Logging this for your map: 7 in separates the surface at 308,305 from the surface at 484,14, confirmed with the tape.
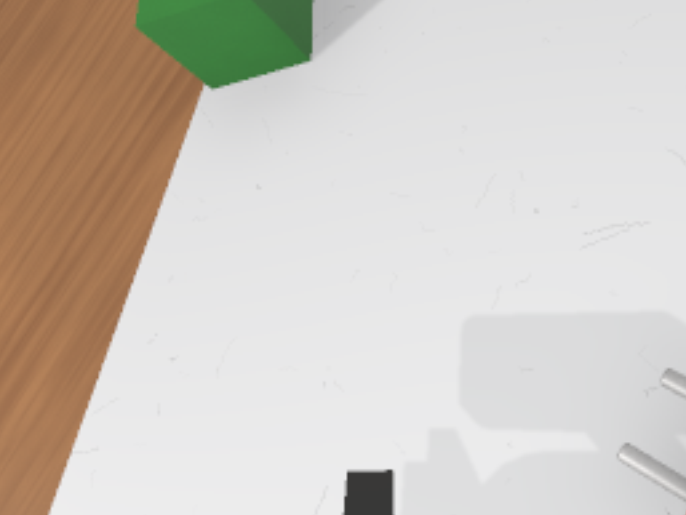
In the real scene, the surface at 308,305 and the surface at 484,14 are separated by 7 in, point to point.
